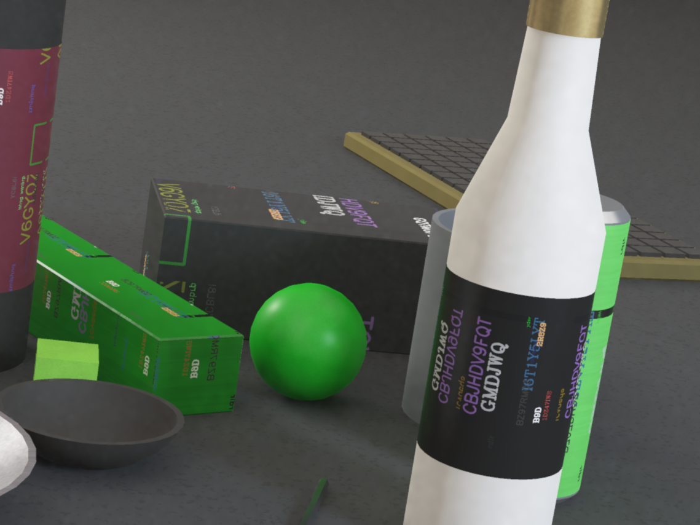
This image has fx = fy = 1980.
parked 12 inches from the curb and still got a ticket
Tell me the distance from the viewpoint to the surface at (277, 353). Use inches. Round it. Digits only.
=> 37
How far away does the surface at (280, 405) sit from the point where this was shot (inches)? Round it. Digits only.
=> 37
